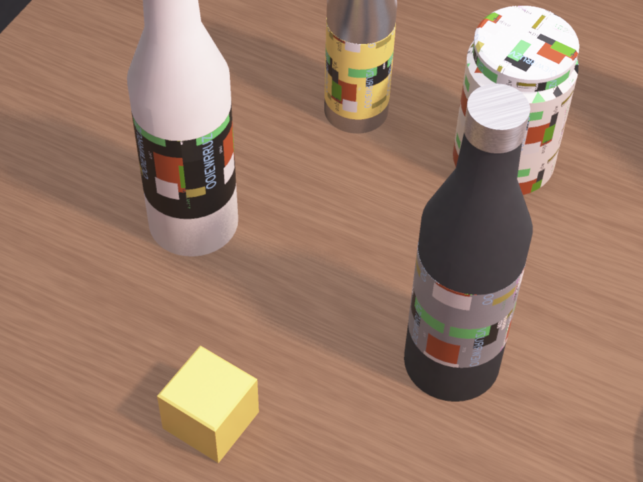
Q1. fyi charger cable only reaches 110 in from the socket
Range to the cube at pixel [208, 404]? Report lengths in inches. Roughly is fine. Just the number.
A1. 29

